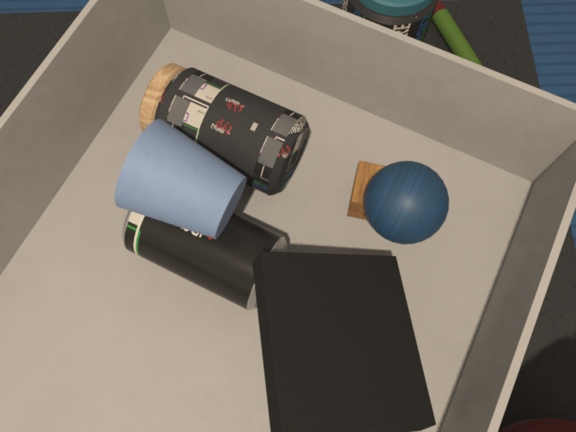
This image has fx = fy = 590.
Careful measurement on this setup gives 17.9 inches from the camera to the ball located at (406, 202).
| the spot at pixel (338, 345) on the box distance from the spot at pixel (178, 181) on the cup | 6.6 inches |
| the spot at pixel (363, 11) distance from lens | 20.1 inches |
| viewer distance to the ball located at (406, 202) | 17.9 inches |
